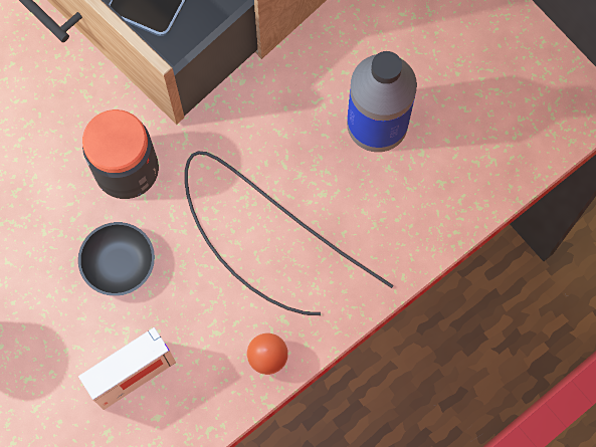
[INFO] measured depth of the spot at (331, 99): 4.6 ft
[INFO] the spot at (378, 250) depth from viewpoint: 4.4 ft
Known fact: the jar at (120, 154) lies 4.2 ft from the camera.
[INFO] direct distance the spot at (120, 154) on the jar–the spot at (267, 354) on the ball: 0.8 ft
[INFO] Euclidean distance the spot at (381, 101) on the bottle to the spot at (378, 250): 0.6 ft
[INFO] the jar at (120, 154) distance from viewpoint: 4.2 ft
